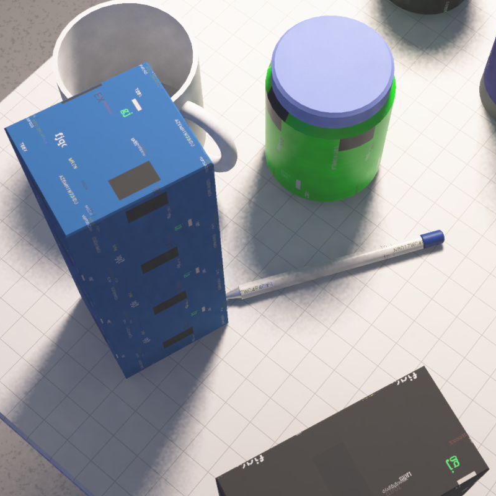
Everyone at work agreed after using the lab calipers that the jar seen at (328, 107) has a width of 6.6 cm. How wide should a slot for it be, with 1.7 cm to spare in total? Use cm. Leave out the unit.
8.3
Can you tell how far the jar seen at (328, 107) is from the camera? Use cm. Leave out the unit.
47.8
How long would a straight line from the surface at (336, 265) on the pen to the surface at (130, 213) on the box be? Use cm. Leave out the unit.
19.3
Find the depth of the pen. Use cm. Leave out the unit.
53.5
